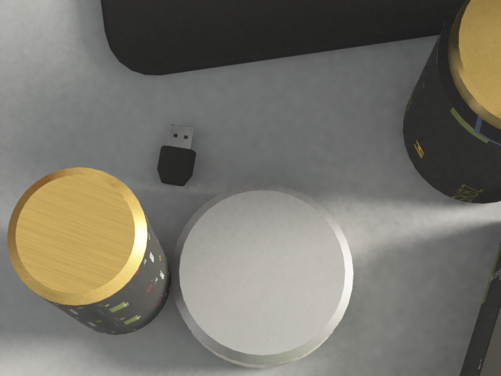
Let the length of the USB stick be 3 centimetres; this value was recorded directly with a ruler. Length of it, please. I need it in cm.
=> I'll go with the given 3 centimetres.
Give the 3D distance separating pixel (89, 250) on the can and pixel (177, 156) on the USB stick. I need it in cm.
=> I get 14 centimetres.
